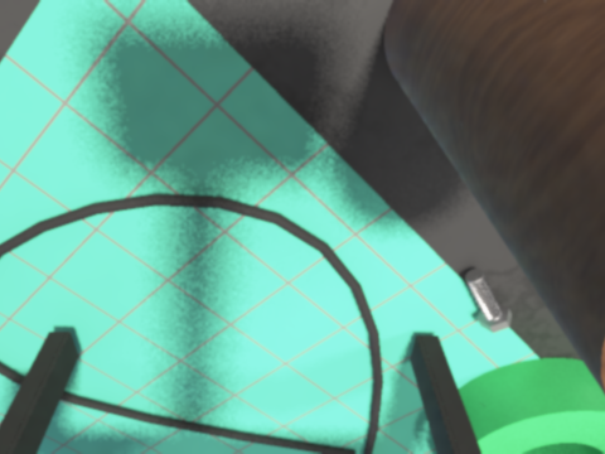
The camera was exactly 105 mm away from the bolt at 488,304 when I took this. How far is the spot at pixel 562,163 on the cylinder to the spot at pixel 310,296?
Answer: 84 mm
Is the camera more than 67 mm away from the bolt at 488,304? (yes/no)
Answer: yes
